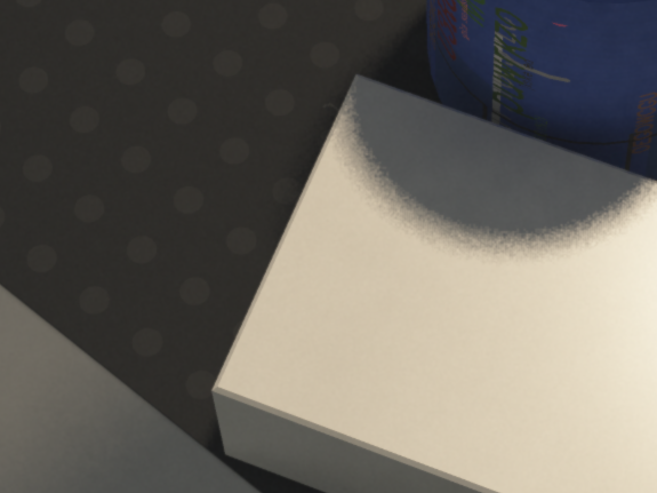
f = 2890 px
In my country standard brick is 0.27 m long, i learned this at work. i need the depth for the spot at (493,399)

around 0.481 m

